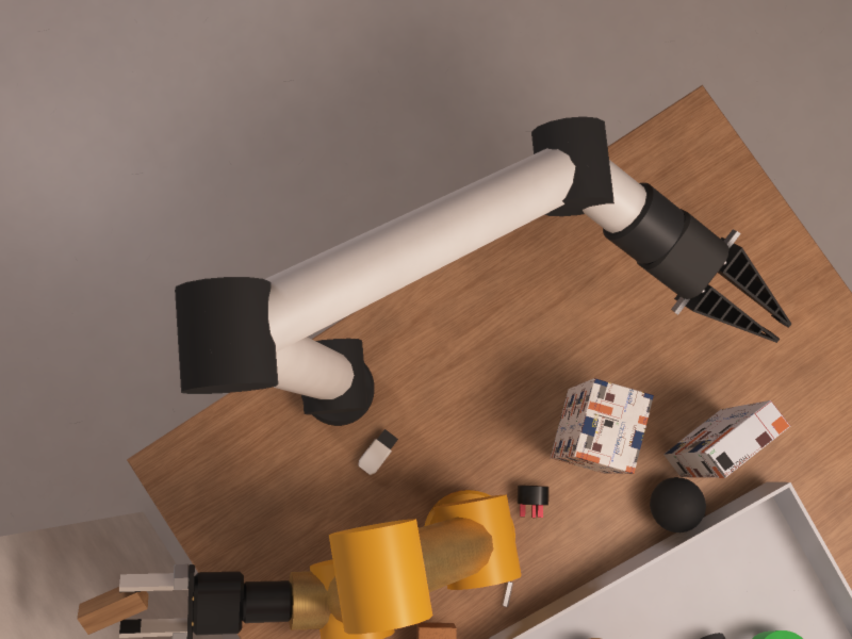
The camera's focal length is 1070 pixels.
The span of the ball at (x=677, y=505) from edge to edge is 65 millimeters.
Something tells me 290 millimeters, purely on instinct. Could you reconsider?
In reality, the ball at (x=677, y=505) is 65 millimeters wide.
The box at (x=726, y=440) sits 1176 millimeters from the camera.
